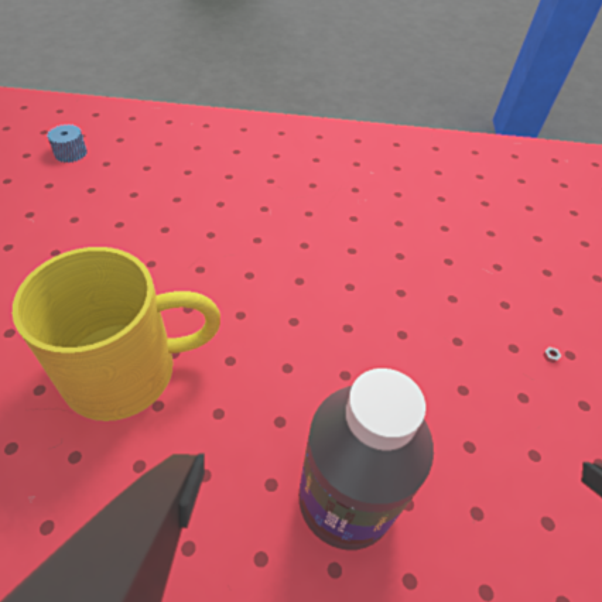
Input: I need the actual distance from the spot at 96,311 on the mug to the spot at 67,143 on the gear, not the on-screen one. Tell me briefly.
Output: It's about 21.5 centimeters.
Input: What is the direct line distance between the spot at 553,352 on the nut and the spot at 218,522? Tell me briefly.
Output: Roughly 26.3 centimeters in a straight line.
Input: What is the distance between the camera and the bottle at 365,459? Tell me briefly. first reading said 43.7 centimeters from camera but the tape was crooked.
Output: About 20.7 centimeters from the camera.
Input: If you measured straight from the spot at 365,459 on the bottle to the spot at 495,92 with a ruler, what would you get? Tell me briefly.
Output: My estimate is 264.4 centimeters.
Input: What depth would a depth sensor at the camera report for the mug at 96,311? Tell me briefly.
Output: Estimated at 34.1 centimeters.
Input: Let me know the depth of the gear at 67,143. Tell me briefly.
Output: 46.3 centimeters, roughly.
